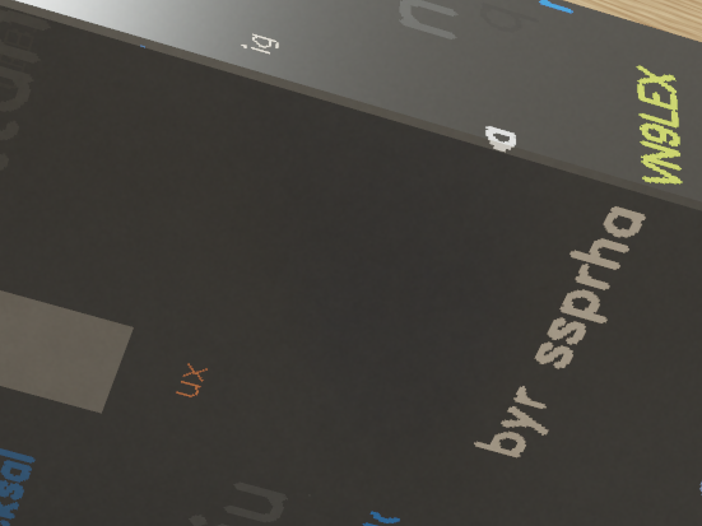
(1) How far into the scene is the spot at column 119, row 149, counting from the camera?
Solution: That's 34.5 cm.
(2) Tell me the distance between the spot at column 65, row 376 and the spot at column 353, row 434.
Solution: Somewhere around 4.1 cm.
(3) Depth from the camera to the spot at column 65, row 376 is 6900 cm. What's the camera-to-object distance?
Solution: 6900 cm can't be right. It looks like about 37.1 cm.
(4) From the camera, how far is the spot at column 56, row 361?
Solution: Maybe 36.9 cm.
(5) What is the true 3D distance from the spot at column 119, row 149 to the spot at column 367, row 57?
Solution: roughly 3.4 cm
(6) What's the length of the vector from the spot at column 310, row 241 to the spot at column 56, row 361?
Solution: Around 4.2 cm.
